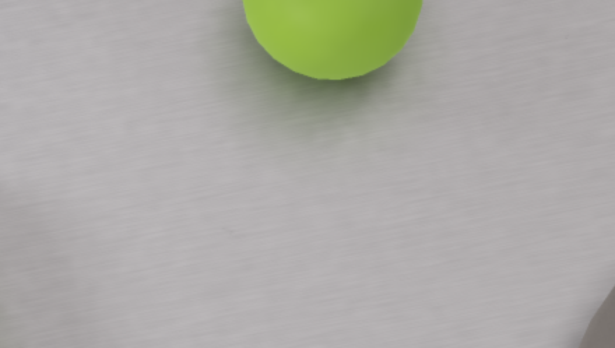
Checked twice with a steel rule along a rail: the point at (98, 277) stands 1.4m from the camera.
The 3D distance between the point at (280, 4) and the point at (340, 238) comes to 0.1m.
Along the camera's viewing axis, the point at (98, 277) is 1.4m out.
